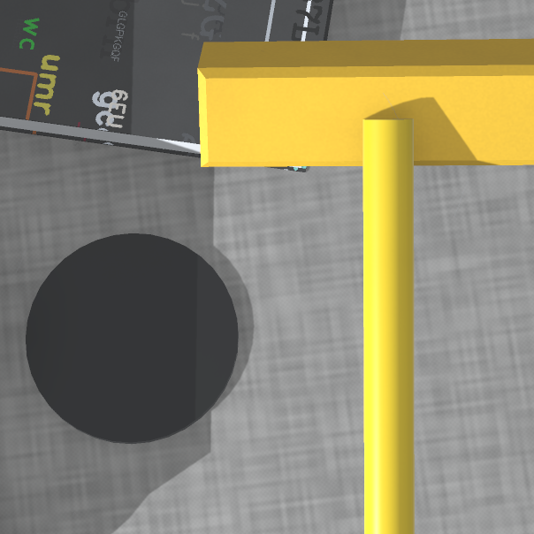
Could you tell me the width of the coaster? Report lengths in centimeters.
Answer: 9.2 centimetres
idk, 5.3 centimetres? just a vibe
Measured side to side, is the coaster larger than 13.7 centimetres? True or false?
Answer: false
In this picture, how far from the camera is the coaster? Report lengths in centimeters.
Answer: 95.9 centimetres
